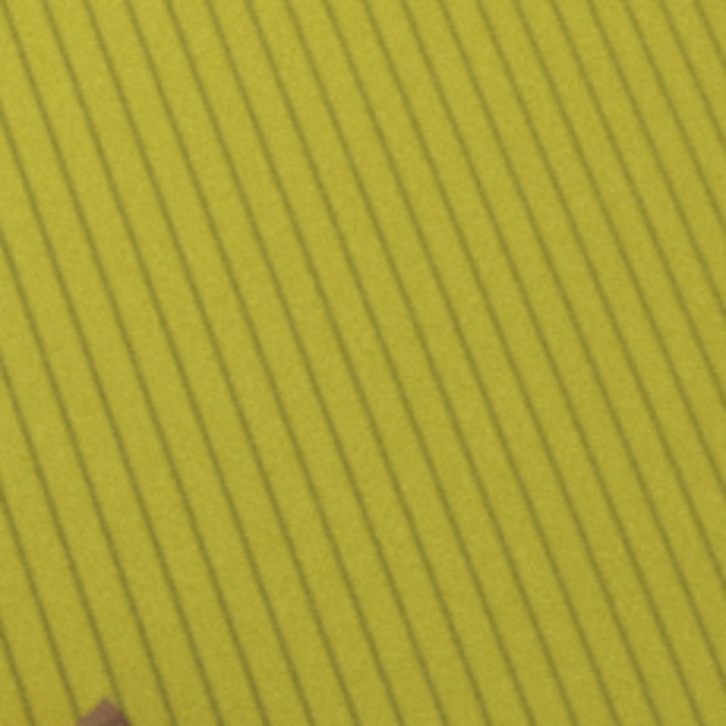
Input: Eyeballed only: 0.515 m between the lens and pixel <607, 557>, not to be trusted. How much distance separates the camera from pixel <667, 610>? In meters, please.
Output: 0.296 m.
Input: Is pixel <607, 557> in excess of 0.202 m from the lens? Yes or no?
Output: Yes.
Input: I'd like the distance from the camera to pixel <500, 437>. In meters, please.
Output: 0.298 m.
